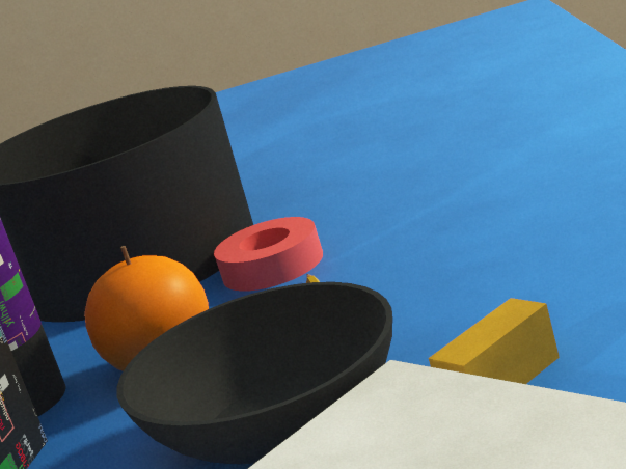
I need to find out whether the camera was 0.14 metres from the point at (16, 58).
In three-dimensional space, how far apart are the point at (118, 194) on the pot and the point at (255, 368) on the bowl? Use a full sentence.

Measured in 3D, the distance from the point at (118, 194) on the pot to the point at (255, 368) on the bowl is 0.181 metres.

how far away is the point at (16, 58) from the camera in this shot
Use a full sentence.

The point at (16, 58) has a depth from the camera of 3.347 metres.

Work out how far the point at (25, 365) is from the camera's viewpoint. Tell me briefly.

The point at (25, 365) sits 0.665 metres from the camera.

